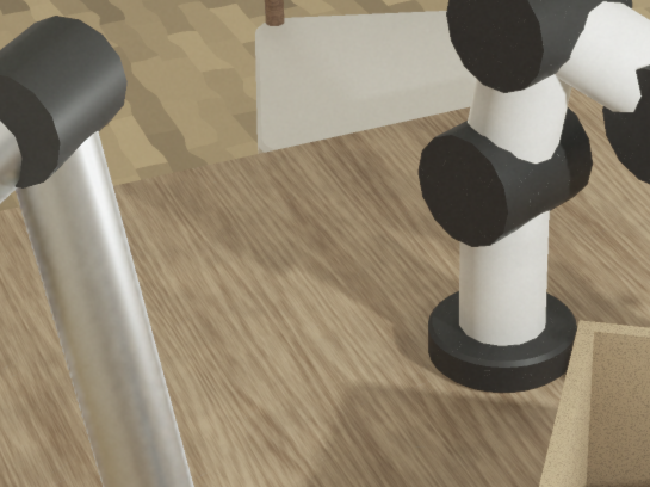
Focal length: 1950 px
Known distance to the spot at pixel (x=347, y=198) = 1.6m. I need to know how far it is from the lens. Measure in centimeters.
That's given as 160 cm.
